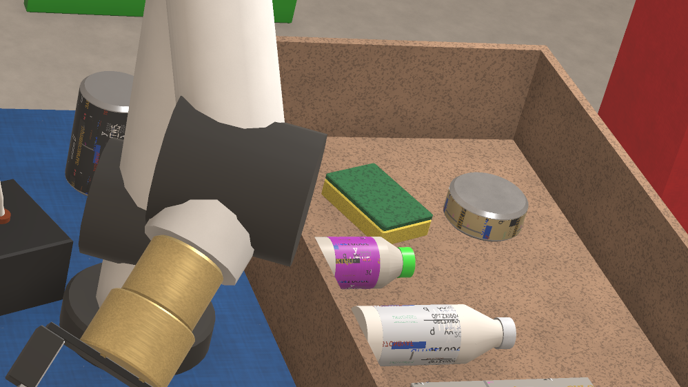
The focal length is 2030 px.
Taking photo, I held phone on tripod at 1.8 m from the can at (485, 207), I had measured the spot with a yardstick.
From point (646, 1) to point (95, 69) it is 1 m.
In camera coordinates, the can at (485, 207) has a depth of 1.8 m.
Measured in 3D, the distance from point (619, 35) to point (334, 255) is 2.5 m.
